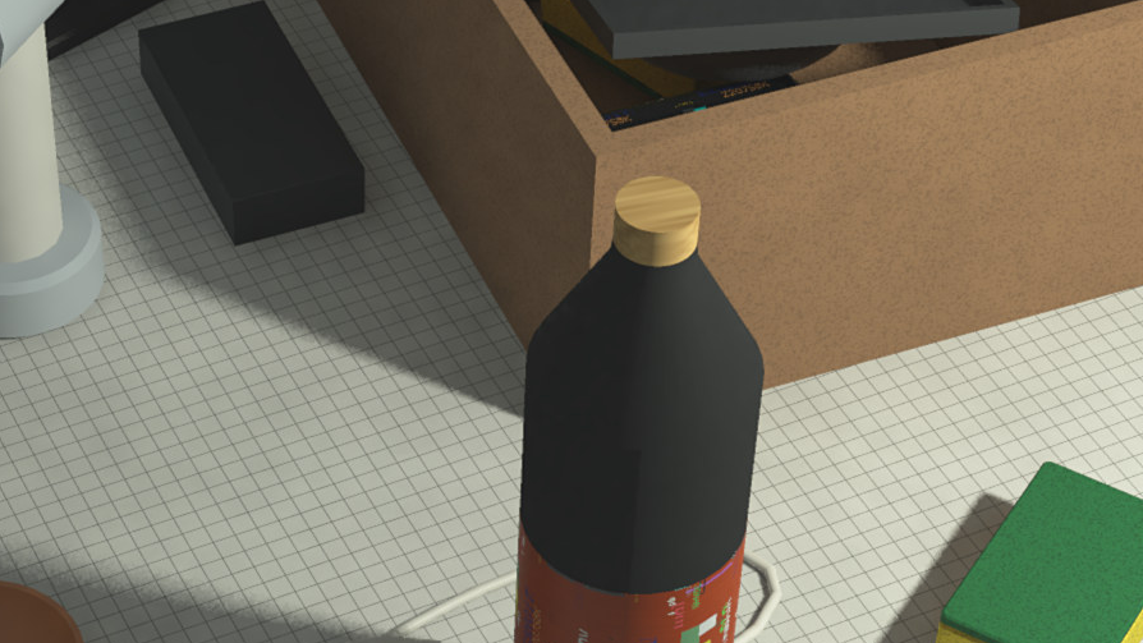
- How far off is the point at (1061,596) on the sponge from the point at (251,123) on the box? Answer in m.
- 0.48 m
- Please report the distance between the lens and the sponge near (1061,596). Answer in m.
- 1.4 m
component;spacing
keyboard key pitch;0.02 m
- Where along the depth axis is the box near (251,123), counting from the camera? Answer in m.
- 1.62 m
